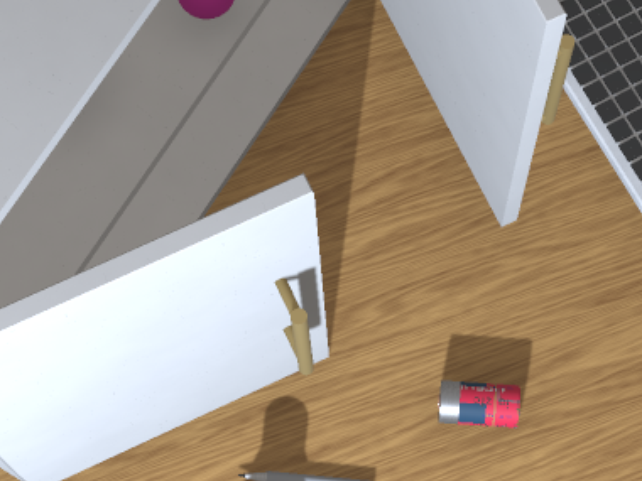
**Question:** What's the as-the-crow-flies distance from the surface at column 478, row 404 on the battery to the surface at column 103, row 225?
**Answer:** Roughly 32.8 cm.

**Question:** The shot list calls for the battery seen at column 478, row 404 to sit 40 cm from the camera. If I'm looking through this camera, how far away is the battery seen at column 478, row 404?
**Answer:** Estimated at 135.5 cm.

